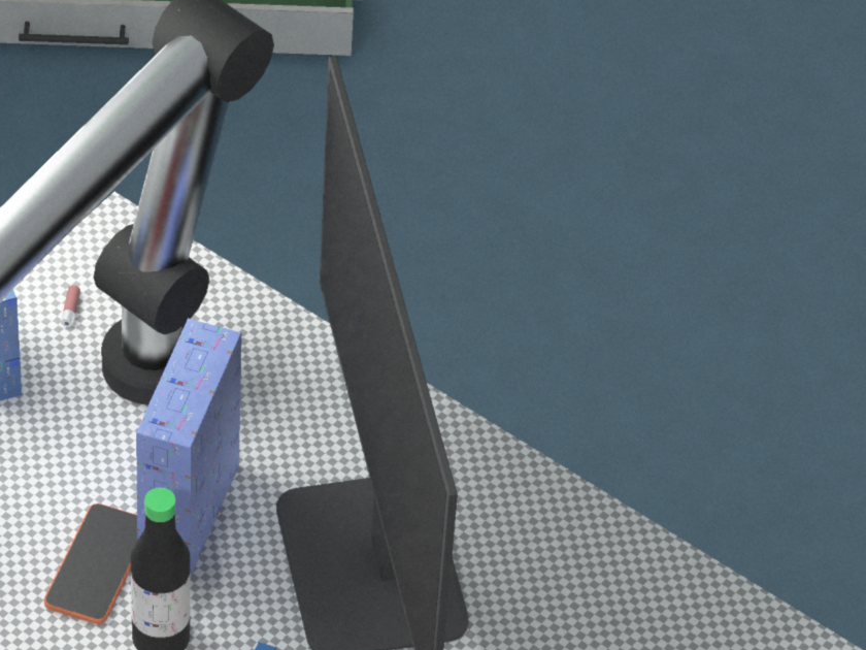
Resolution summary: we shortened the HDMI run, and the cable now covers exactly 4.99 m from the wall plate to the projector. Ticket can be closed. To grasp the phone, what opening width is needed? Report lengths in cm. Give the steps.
Distance ≈ 406.7 cm
Edges: (68, 549), (126, 578)
Size in the image = sqrt((126 - 68)^2 + (578 - 549)^2) = 65 px
Focal length ≈ 3890 px
Actual size = distance * size in the image / focal length = 406.7 * 65 / 3890 = 6.8 cm
